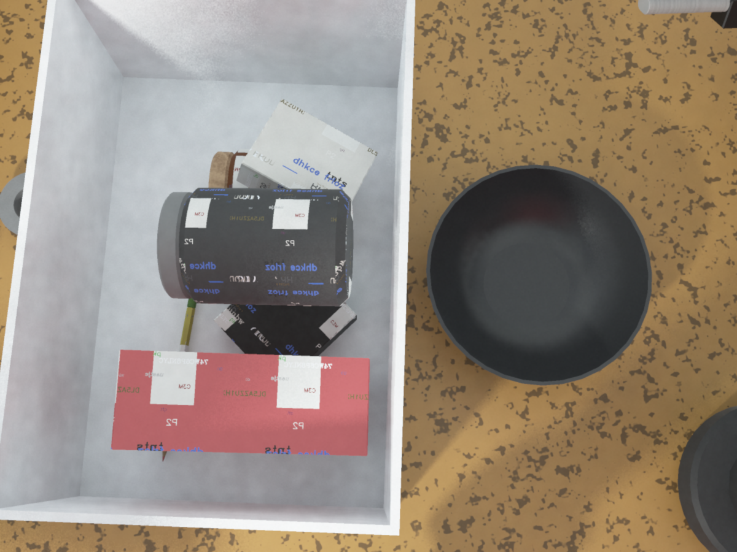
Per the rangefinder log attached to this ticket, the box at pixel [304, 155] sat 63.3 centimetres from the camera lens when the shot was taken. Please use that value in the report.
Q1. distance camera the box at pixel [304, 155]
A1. 63.3 centimetres.

